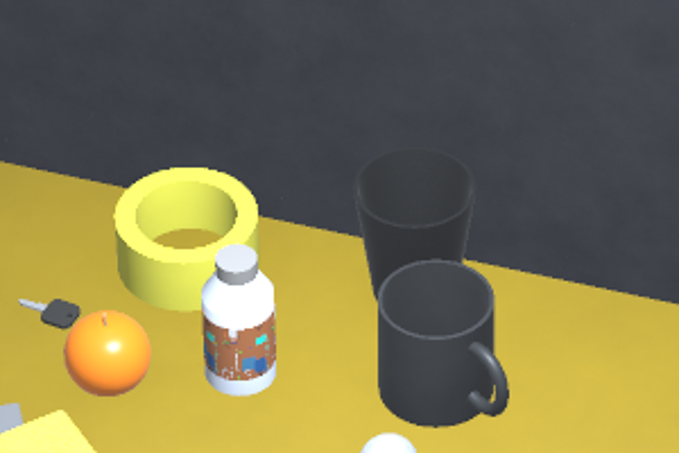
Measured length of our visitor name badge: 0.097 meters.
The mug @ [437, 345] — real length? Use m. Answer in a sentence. I make the mug @ [437, 345] about 0.12 meters.
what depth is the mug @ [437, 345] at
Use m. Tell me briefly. Maybe 3.22 meters.
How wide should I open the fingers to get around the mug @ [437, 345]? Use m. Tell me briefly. 0.08 meters wide.
